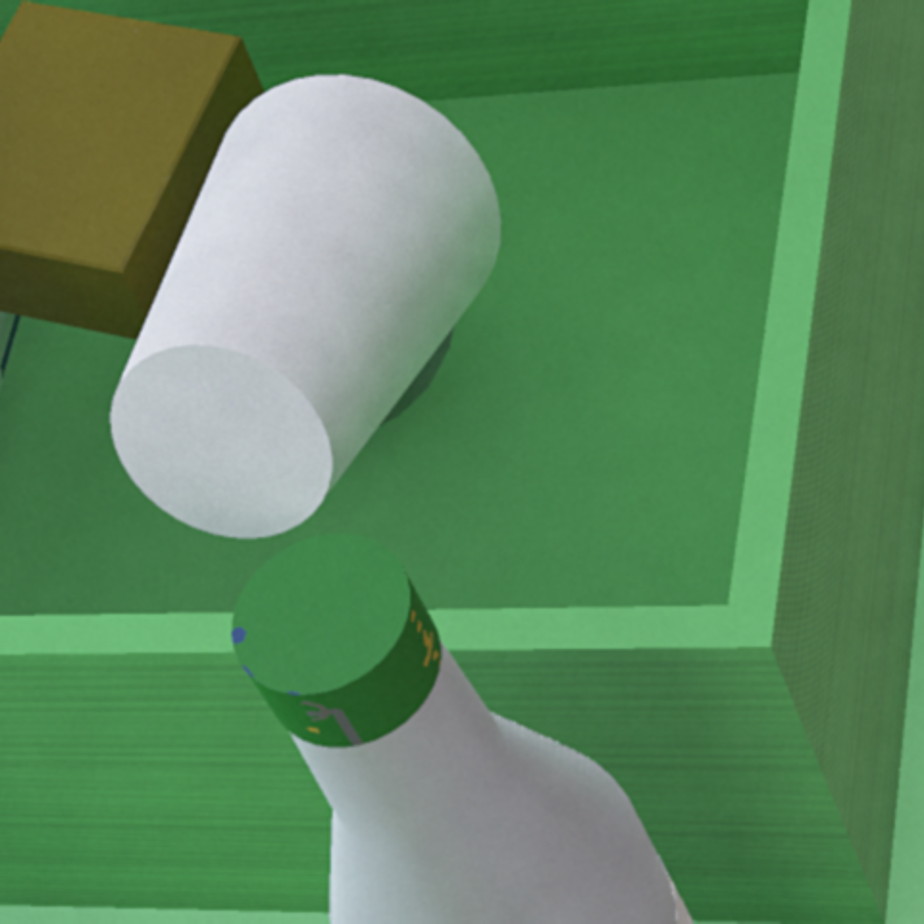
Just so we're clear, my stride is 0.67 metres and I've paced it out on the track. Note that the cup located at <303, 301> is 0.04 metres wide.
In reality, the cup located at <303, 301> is 0.04 metres wide.
